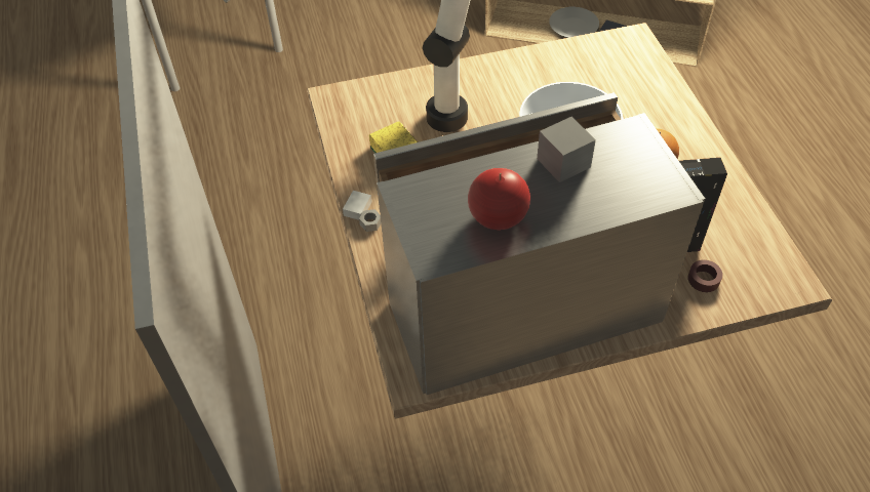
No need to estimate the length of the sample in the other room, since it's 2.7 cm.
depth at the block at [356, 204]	147 cm
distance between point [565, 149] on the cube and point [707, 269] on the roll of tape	42 cm
